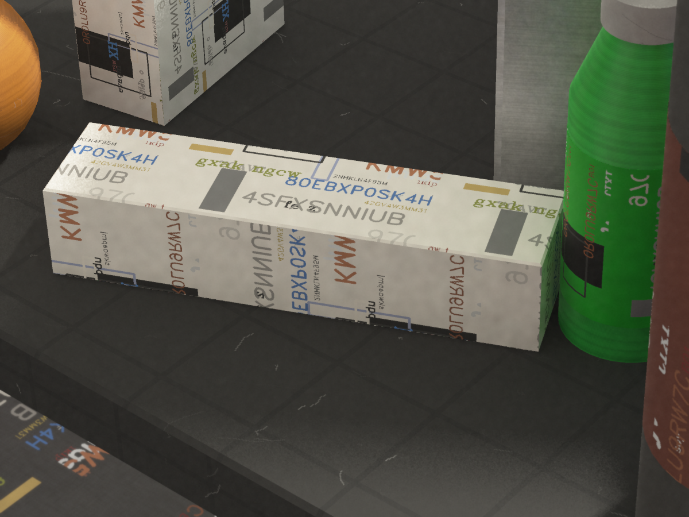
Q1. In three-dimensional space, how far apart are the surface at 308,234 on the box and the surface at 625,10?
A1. 139 millimetres

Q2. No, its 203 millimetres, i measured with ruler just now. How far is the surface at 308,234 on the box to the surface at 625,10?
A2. 203 millimetres

